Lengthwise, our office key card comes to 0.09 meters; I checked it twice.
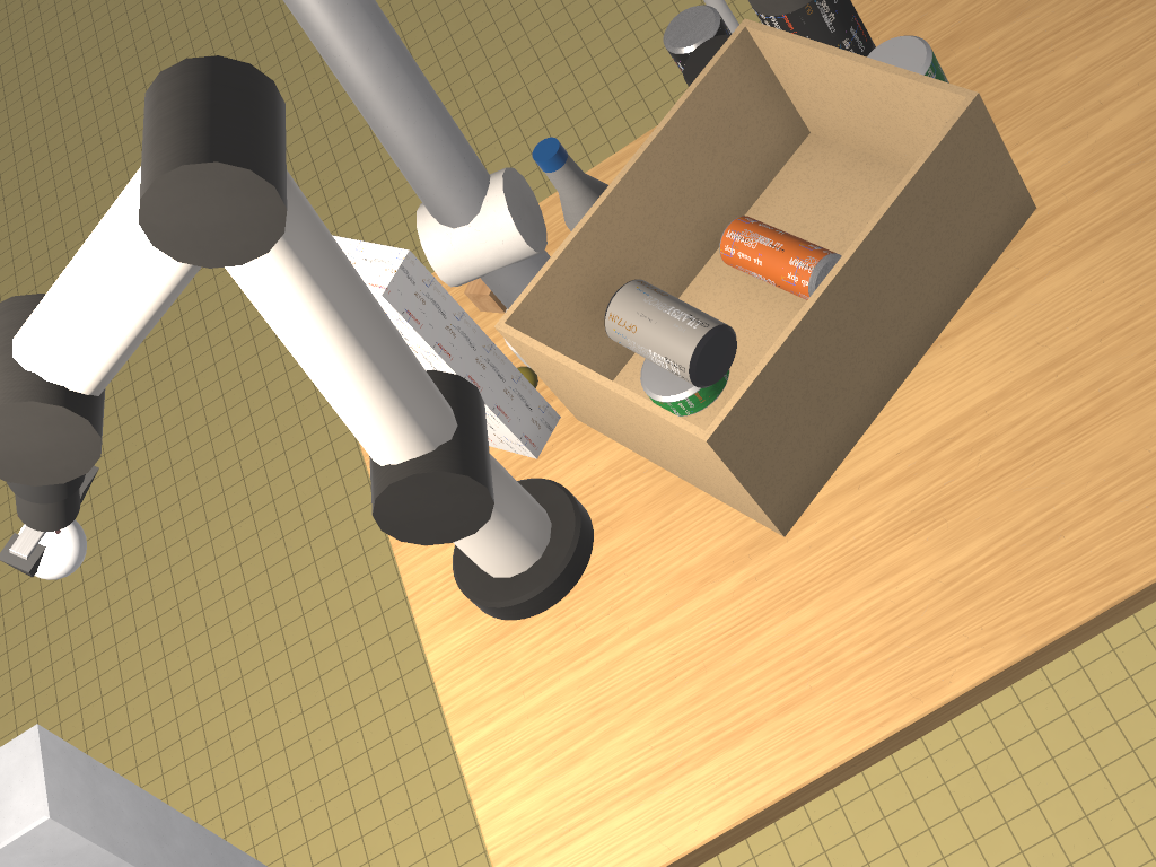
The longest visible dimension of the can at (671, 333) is 0.13 meters.
